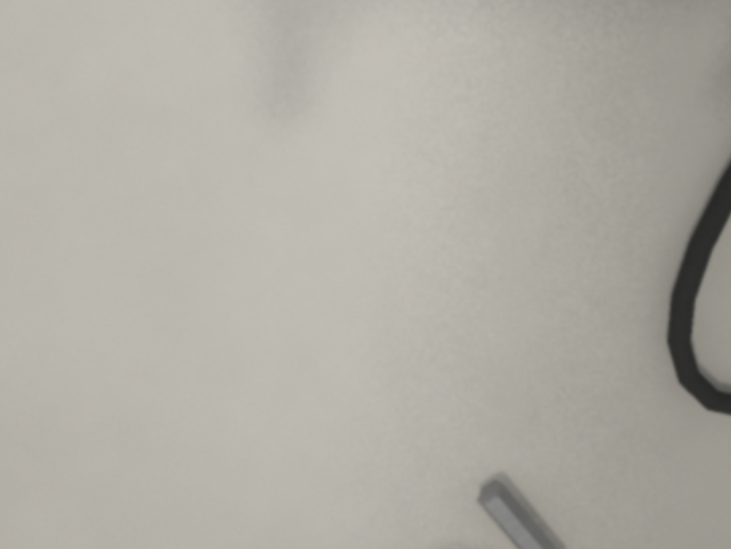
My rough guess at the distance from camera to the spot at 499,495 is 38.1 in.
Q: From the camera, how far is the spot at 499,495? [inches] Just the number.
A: 10
